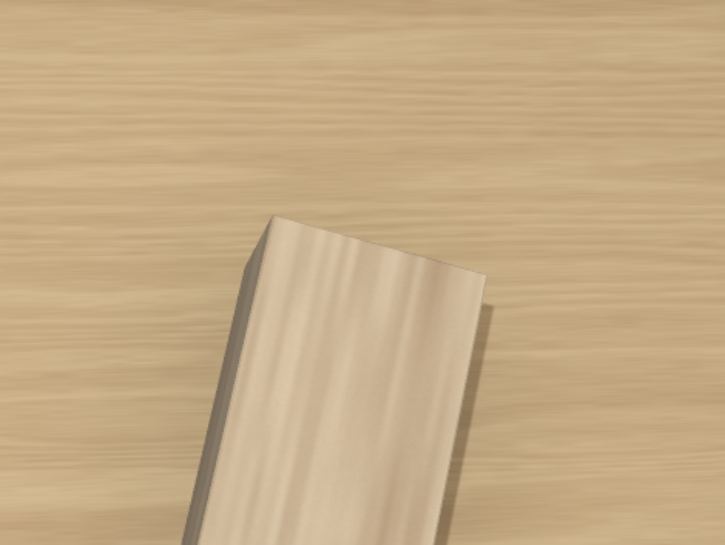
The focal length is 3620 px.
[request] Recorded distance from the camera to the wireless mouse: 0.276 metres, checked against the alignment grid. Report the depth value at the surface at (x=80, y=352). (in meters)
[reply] 0.833
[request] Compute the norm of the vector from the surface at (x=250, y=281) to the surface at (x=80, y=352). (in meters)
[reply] 0.043
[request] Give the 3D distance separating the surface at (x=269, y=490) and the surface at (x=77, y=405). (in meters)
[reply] 0.058
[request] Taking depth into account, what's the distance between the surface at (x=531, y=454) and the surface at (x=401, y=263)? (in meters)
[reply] 0.06
